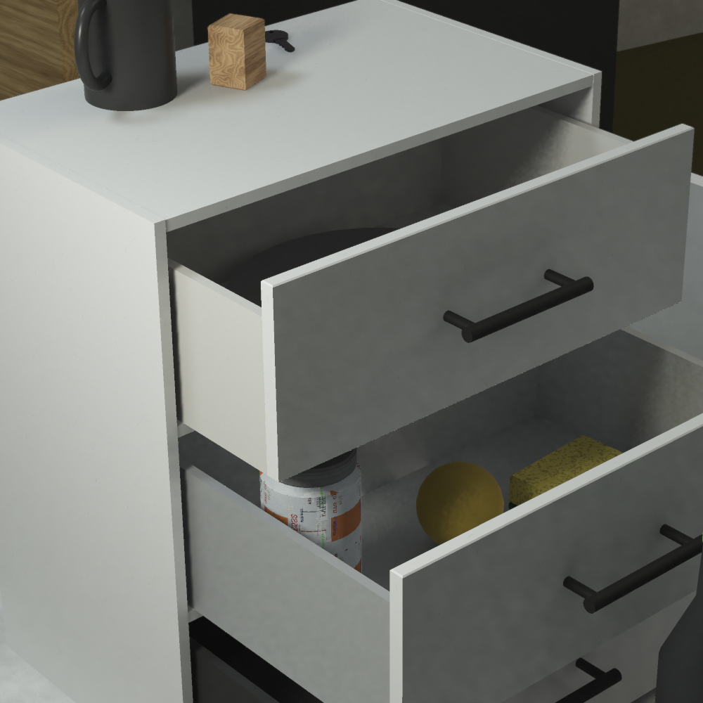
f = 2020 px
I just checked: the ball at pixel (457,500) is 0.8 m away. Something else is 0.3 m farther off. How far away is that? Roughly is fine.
1.1 m
